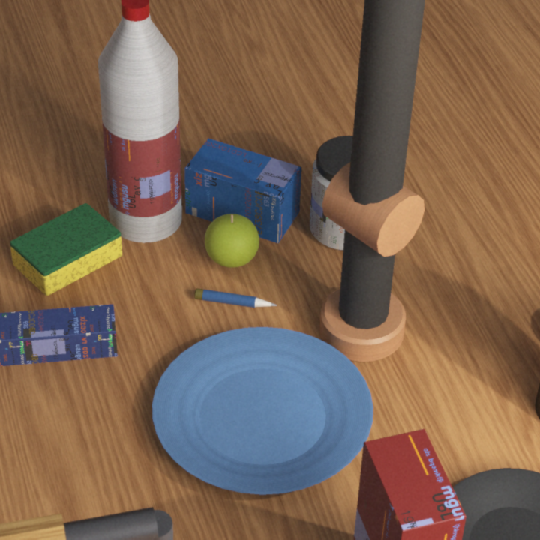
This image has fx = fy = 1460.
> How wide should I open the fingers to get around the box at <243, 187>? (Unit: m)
0.08 m
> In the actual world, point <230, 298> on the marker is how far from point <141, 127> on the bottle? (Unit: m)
0.22 m
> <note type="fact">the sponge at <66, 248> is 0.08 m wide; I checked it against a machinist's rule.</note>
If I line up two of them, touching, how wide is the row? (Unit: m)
0.16 m
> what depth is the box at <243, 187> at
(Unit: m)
1.74 m
